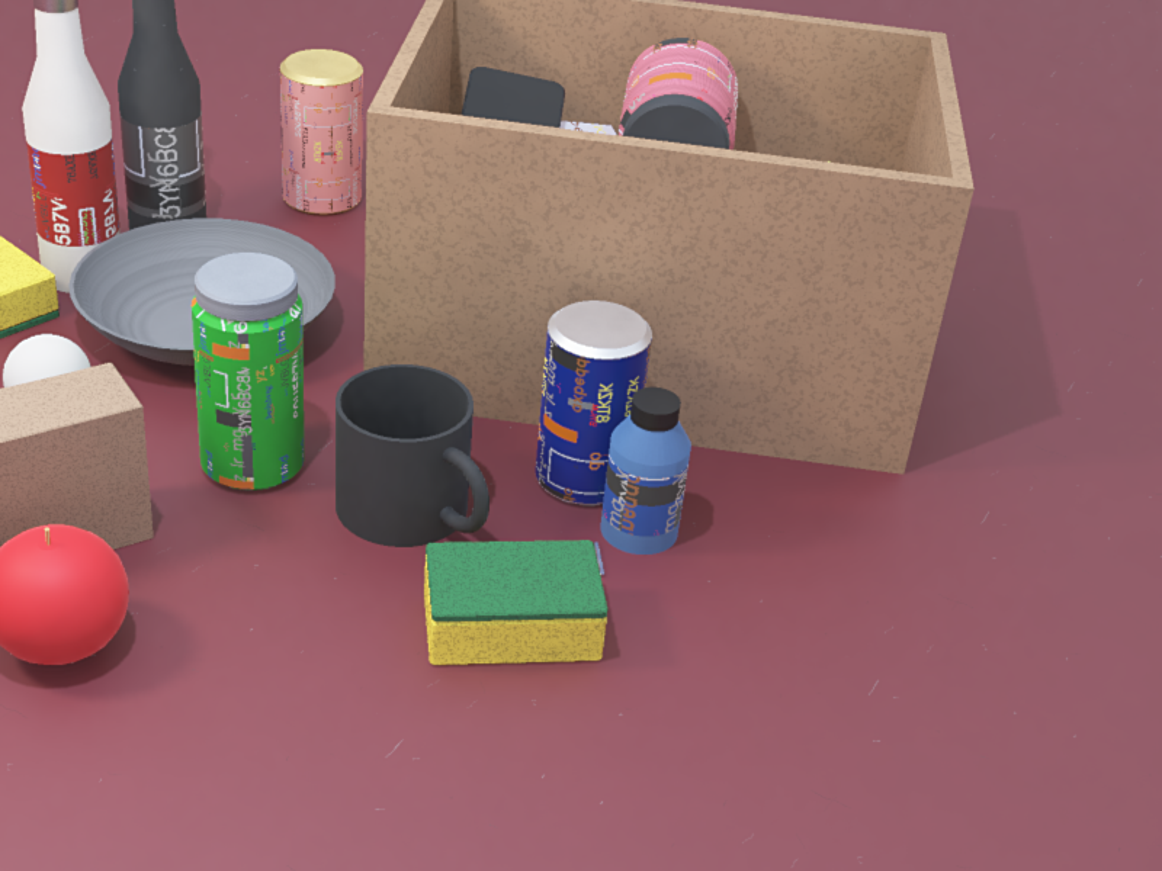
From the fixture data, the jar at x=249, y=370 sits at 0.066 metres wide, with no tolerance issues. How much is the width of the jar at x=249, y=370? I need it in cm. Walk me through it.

Physical span = 6.6 cm (given)
Answer: 6.6 cm
